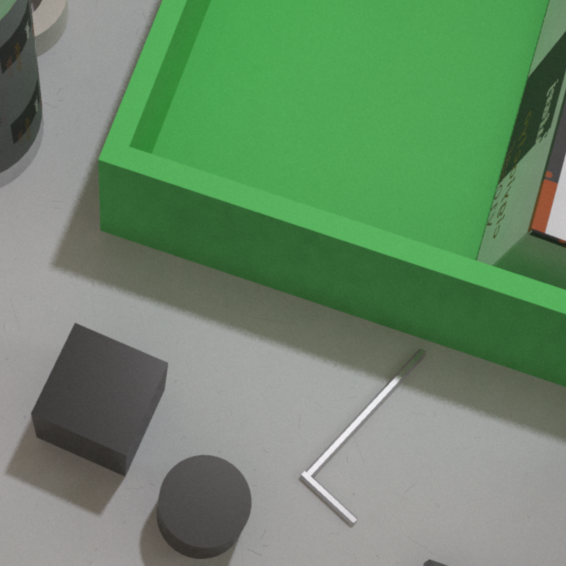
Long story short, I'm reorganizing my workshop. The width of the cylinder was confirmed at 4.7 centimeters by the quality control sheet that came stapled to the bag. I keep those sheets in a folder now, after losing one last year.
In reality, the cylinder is 4.7 centimeters wide.
